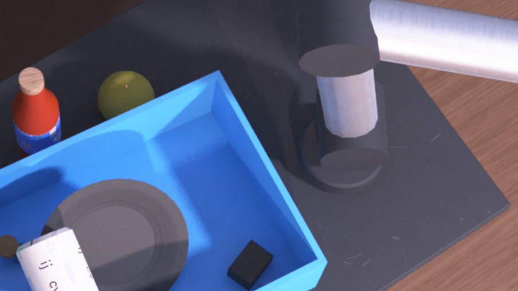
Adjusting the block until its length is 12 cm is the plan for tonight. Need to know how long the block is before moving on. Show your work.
Distance from the camera ~ 197.1 cm
Opposite edges: (236, 282), (263, 248)
Apparent size = sqrt((263 - 236)**2 + (282 - 248)**2) = 43 px
Focal length ~ 1460 px
True size = distance from the camera * apparent size / focal length = 197.1 * 43 / 1460 = 5.8 cm
